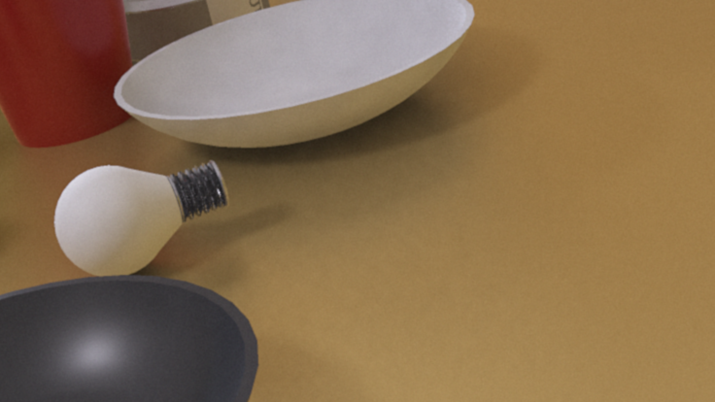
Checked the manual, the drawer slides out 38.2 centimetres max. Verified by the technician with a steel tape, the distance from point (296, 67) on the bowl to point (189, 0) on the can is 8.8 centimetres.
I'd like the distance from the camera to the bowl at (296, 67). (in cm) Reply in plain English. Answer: It's 52.9 centimetres away.
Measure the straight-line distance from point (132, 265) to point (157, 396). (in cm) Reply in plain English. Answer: It comes to 8.4 centimetres.
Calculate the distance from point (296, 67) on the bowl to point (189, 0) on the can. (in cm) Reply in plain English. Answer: It comes to 8.8 centimetres.
